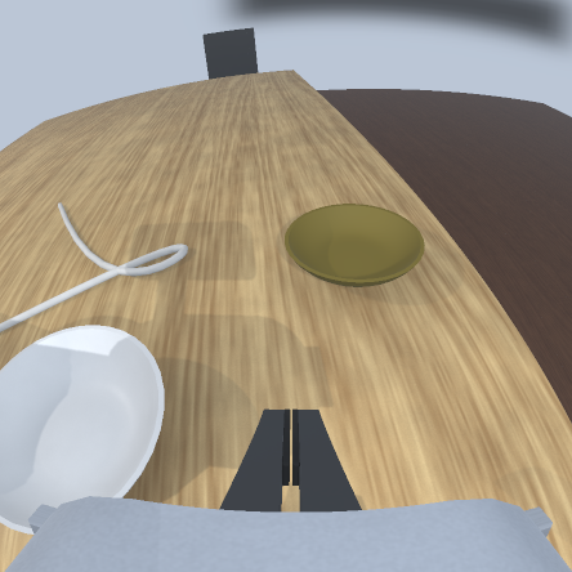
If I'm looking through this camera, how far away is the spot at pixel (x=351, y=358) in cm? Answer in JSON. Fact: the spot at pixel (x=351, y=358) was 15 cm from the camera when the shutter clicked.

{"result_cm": 15}

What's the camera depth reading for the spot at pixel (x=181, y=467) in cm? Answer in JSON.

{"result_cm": 11.7}

